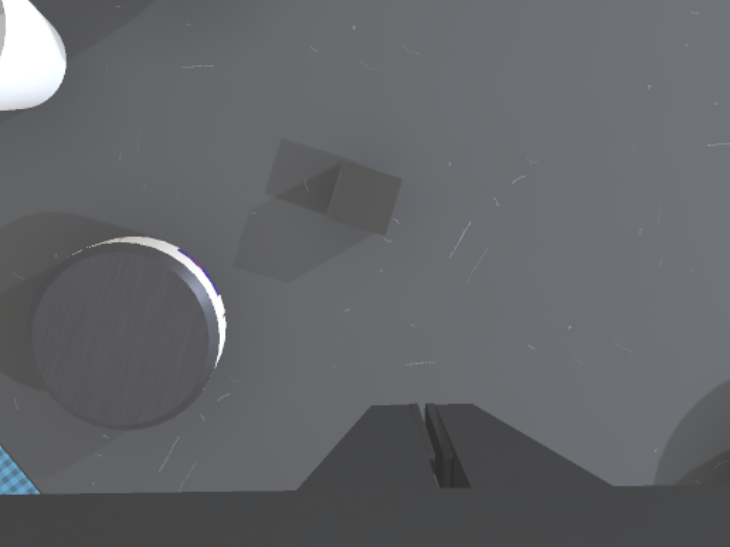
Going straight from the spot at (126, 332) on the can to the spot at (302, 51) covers 15.1 centimeters.
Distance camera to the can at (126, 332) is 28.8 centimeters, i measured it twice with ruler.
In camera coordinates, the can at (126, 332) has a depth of 28.8 centimeters.
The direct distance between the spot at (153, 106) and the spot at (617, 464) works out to 26.8 centimeters.
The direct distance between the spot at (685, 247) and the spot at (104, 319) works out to 25.7 centimeters.
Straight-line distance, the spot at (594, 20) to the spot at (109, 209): 22.8 centimeters.
